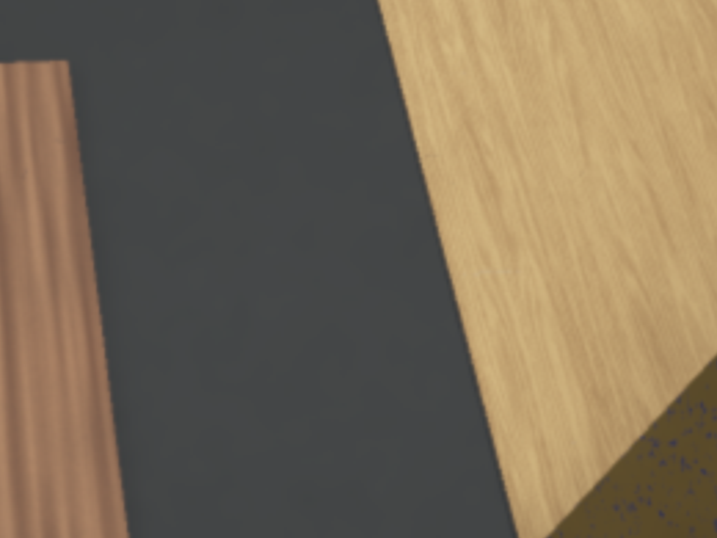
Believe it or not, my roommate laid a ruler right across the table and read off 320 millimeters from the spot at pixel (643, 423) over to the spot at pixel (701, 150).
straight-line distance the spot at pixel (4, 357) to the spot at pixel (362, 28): 113 millimeters
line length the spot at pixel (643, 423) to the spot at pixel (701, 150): 320 millimeters
